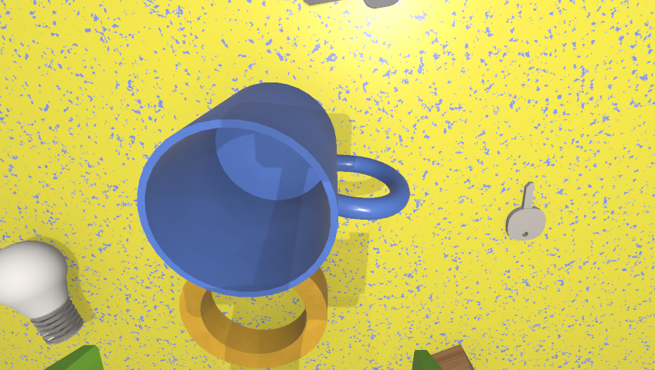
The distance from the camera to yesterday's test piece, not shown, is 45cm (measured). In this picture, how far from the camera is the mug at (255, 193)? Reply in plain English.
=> Measured from the camera, the mug at (255, 193) is 24.3cm away.
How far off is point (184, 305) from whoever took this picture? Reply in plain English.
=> Along the camera's viewing axis, point (184, 305) is 25.6cm out.
